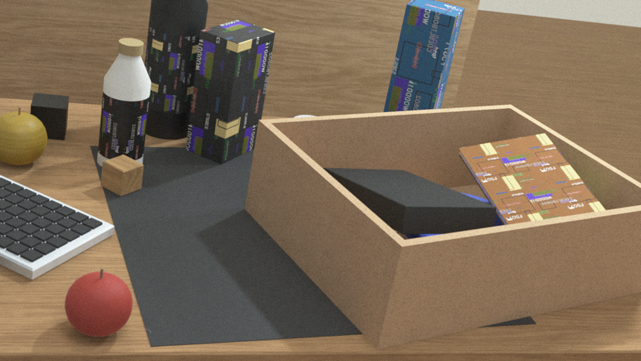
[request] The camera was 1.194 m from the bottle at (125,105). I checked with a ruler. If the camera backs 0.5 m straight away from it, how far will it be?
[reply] 1.694 m
